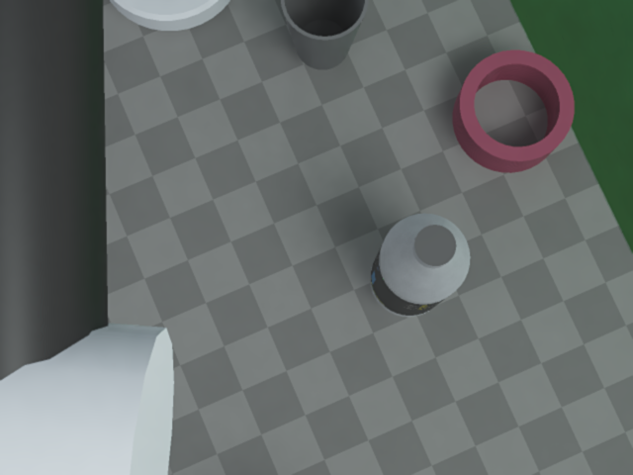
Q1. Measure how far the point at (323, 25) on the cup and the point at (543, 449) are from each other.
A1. Approximately 0.436 m.

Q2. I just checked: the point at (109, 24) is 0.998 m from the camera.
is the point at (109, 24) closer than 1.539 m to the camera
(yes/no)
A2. yes

